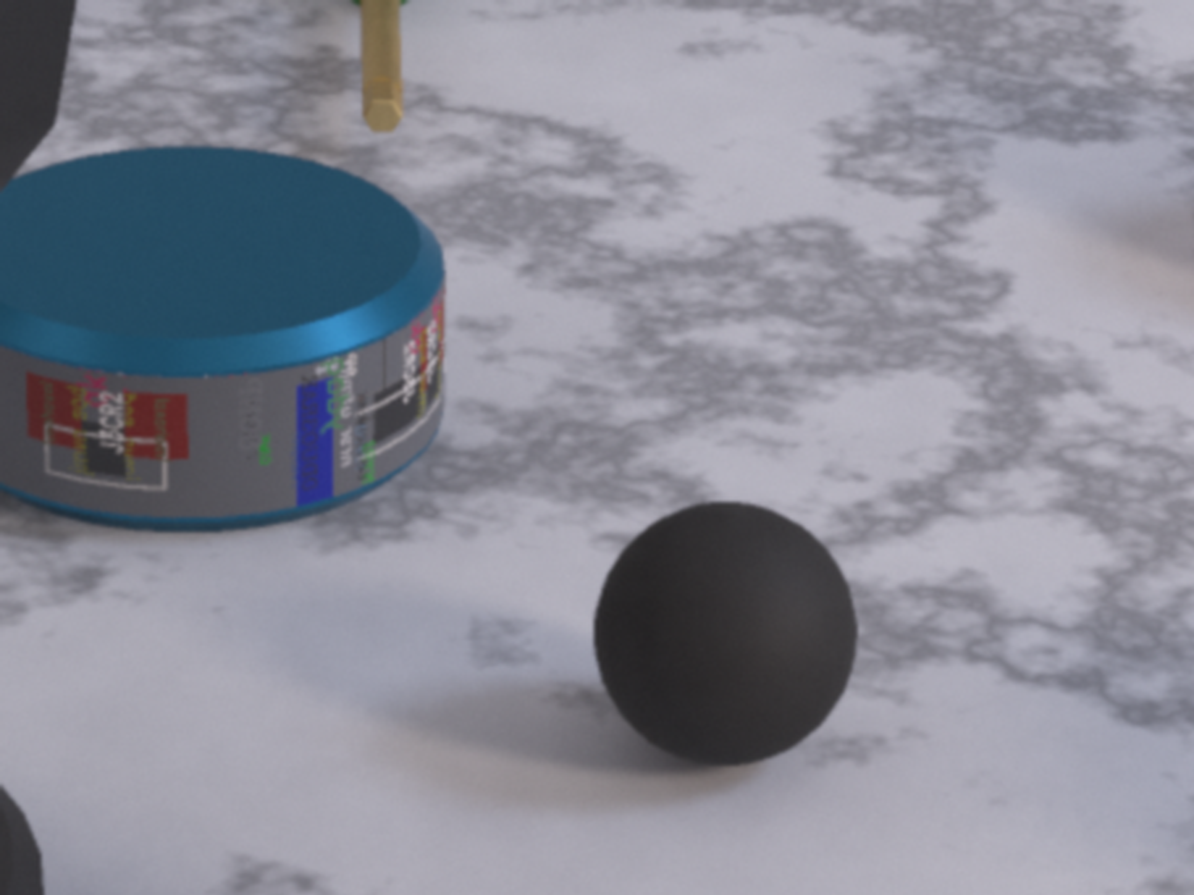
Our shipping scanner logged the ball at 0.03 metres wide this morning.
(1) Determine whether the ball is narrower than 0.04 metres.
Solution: yep
